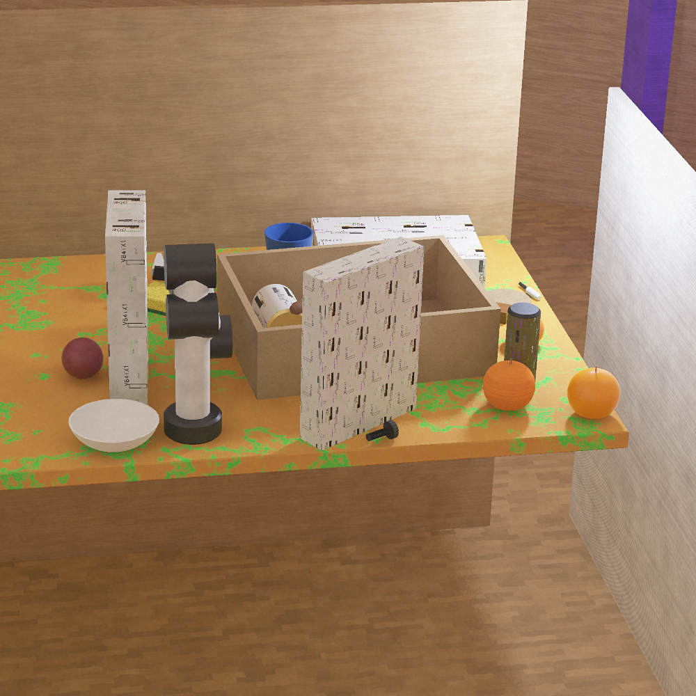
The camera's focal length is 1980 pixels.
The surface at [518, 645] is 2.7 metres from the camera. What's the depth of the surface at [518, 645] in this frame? 2.7 metres
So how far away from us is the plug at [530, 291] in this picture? 2.57 metres
